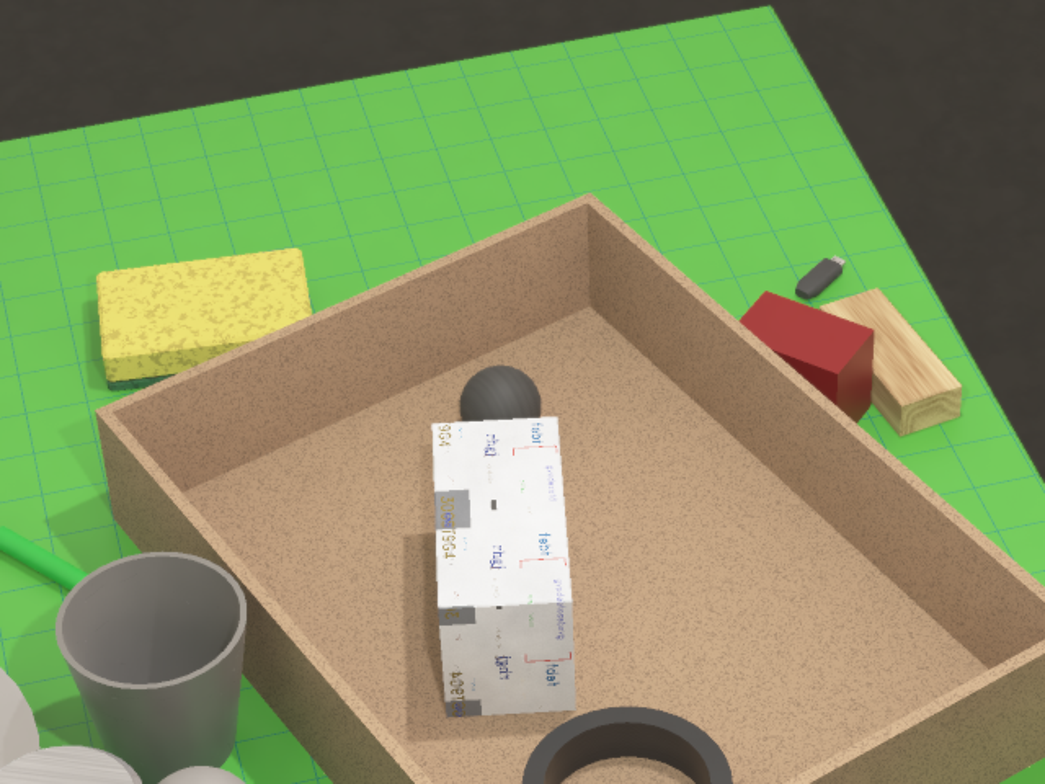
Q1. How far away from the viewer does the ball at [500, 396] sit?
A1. 1.55 m.

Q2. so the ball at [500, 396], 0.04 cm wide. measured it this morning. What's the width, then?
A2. It looks closer to 0.04 m, so I'd double-check that 0.04 cm.

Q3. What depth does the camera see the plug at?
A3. 1.66 m.

